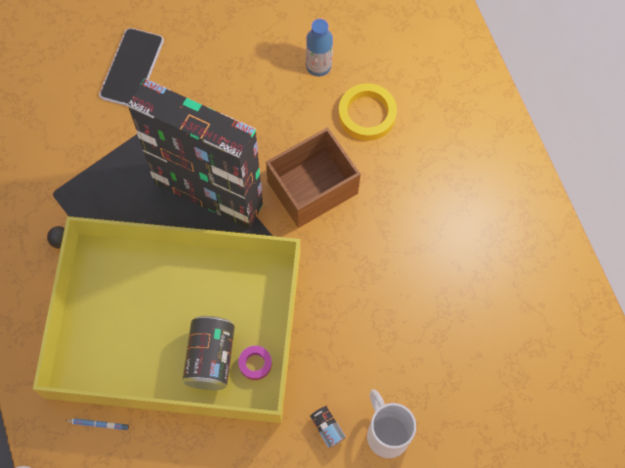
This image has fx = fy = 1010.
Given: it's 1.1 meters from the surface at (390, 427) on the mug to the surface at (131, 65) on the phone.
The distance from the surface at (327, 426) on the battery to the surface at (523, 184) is 0.76 meters.
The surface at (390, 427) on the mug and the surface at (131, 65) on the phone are 1.1 meters apart.
